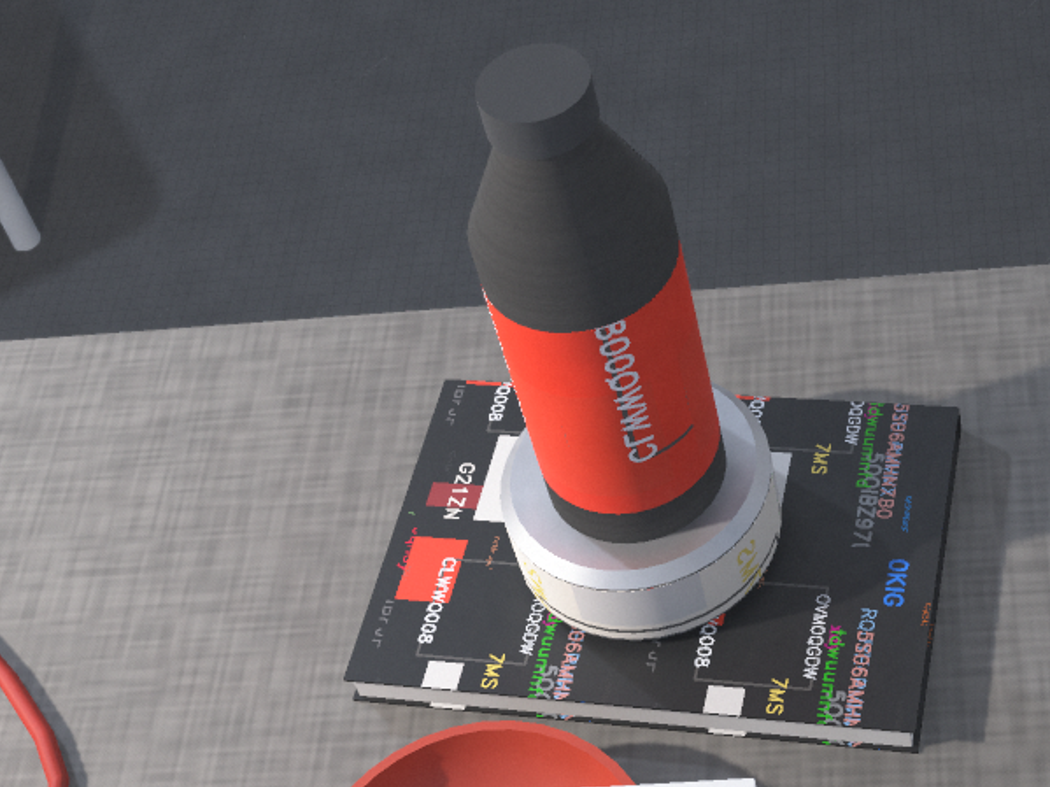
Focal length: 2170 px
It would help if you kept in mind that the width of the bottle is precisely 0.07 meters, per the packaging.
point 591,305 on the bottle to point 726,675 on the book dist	0.18 meters
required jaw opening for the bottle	0.07 meters
